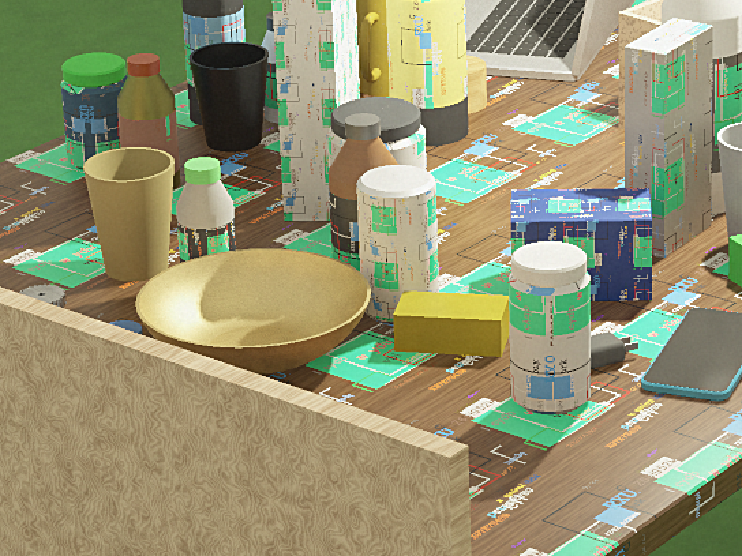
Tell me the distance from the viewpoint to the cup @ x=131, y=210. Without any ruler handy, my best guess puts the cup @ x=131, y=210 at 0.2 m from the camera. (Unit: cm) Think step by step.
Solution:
Physical size ≈ 12.0 cm
Edges: (128, 147), (128, 281)
Apparent size = 281 - 147 = 134 px
Focal length ≈ 2930 px
Depth = focal length * physical size / apparent size = 2930 * 12.0 / 134 = 262.4 cm
